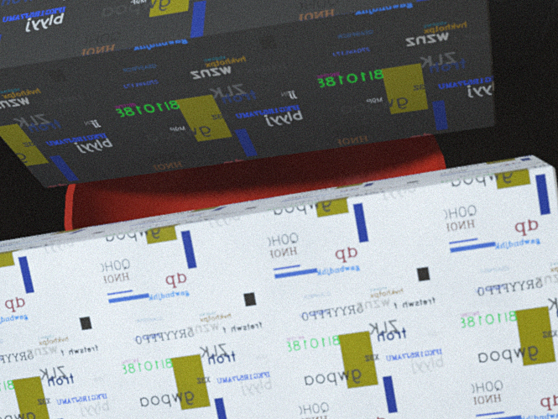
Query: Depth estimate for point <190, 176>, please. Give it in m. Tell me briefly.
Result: Relative to the camera, point <190, 176> sits at a depth of 0.414 m.
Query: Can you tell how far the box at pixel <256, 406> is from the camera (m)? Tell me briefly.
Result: Seen from the camera, the box at pixel <256, 406> lies at a depth of 0.263 m.
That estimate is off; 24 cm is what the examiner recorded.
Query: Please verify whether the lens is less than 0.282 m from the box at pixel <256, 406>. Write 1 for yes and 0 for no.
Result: 1
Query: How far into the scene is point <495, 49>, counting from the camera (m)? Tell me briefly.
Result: The depth of point <495, 49> is 0.458 m.
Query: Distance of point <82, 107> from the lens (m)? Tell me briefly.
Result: Seen from the camera, point <82, 107> lies at a depth of 0.301 m.
